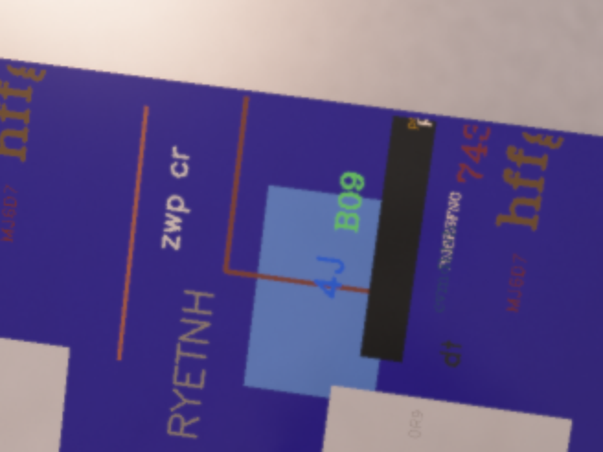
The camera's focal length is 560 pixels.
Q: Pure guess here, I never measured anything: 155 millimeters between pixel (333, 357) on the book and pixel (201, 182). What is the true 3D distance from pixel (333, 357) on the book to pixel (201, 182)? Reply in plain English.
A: It's about 43 millimeters.
